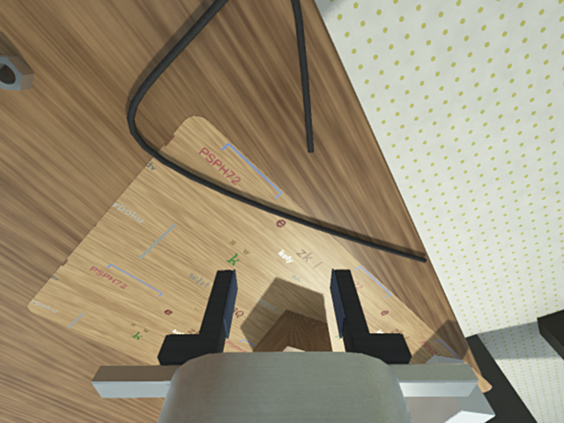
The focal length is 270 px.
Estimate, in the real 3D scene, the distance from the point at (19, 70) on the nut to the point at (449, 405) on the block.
around 20.6 in
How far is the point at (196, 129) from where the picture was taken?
around 8.1 in
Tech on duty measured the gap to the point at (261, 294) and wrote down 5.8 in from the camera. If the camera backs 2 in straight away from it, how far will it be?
7.8 in
